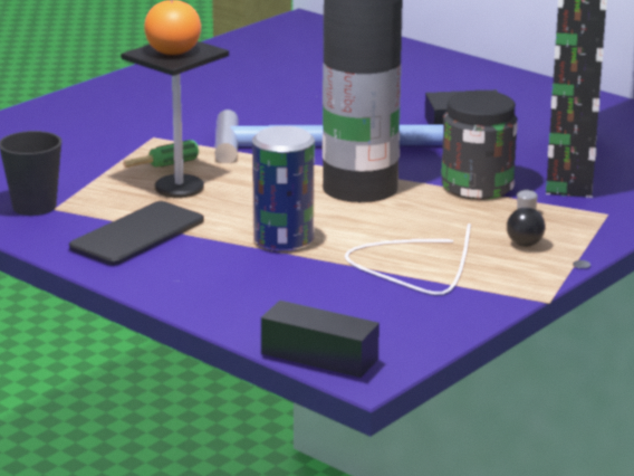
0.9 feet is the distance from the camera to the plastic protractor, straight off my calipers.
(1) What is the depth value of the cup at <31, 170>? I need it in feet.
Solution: 6.3
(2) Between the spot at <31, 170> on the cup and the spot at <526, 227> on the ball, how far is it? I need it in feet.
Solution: 1.8
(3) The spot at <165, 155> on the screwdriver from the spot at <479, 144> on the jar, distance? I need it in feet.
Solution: 1.2
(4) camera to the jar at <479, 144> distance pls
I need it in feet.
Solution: 6.4
